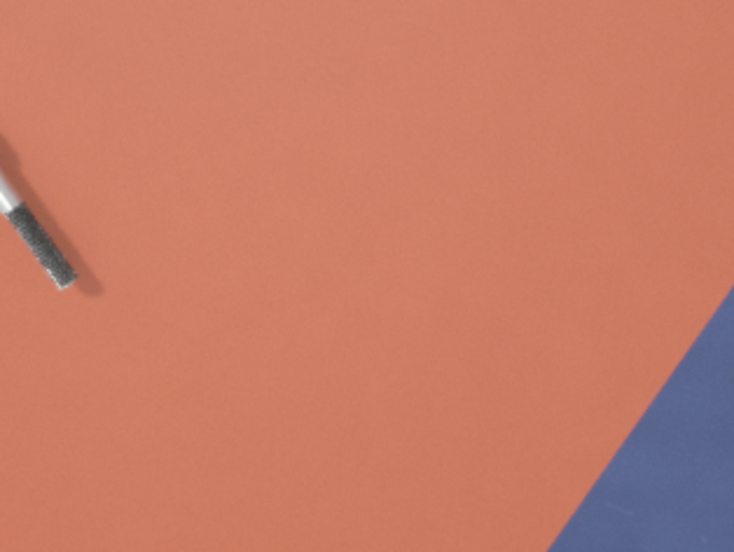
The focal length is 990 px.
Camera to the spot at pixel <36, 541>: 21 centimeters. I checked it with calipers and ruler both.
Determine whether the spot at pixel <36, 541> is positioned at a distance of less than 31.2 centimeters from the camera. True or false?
True.
